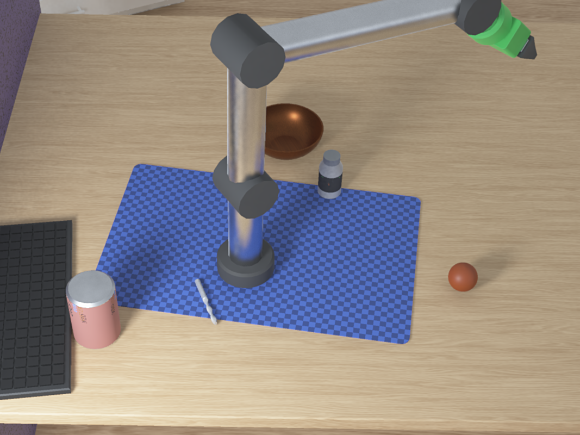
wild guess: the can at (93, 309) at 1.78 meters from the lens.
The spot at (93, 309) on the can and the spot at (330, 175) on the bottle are 0.51 meters apart.
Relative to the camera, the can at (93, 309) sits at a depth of 1.56 meters.
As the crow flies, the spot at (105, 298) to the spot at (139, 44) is 0.8 meters.
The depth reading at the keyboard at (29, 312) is 1.66 meters.
